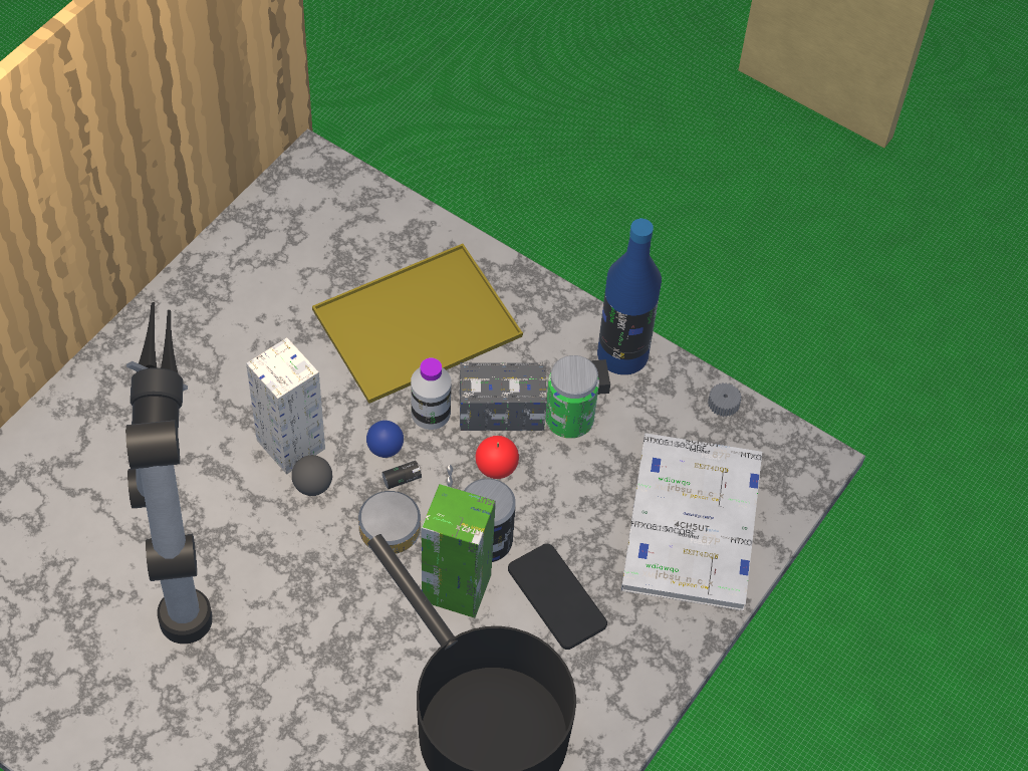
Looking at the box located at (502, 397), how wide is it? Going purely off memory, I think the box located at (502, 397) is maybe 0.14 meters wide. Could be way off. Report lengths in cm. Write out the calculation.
Distance from the camera ≈ 271.5 cm
Edge pixels: (460, 397), (546, 397)
Span in pixels = 546 - 460 = 86 px
Focal length ≈ 1940 px
Real span = distance from the camera * span in pixels / focal length = 271.5 * 86 / 1940 = 12.0 cm
